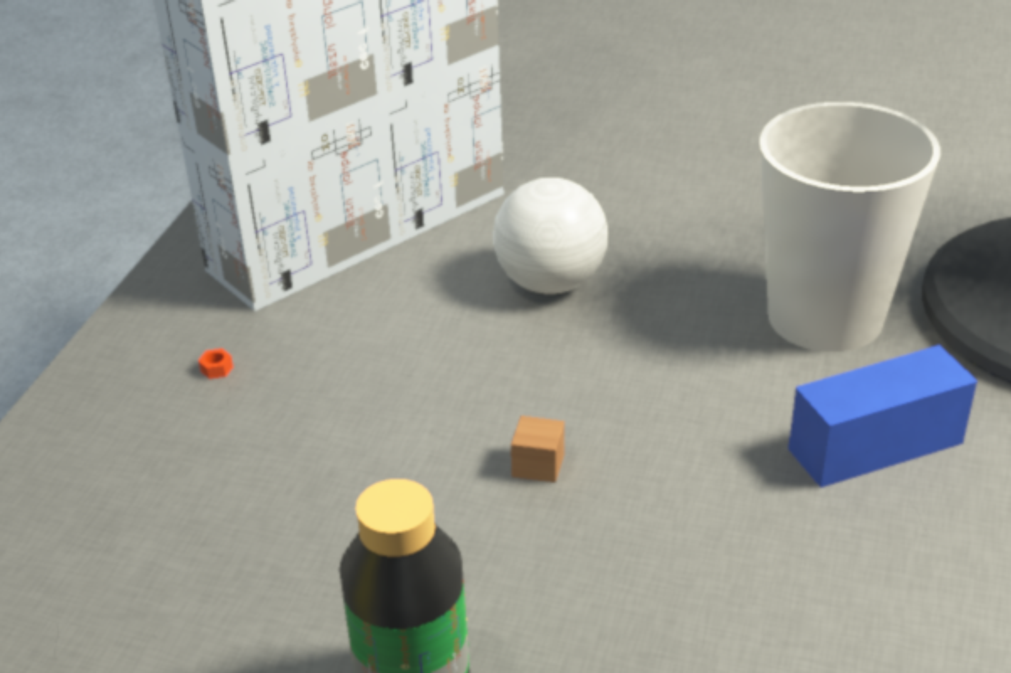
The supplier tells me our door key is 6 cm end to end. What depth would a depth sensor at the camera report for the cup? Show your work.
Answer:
Actual span ≈ 13.4 cm
Endpoints: (850, 103), (850, 349)
Span in pixels = 349 − 103 = 246 px
Focal length ≈ 1460 px
Depth = focal length × actual span ÷ span in pixels = 1460 × 13.4 ÷ 246 = 79.5 cm
